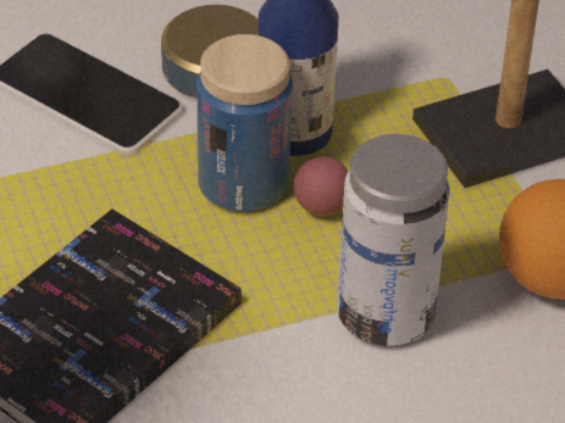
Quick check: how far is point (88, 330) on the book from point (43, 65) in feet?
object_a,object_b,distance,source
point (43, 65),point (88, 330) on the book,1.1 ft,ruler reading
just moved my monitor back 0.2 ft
1.1 ft
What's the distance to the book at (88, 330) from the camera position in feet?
5 ft
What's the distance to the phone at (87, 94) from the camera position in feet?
5.6 ft
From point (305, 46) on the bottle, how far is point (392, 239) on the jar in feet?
0.8 ft
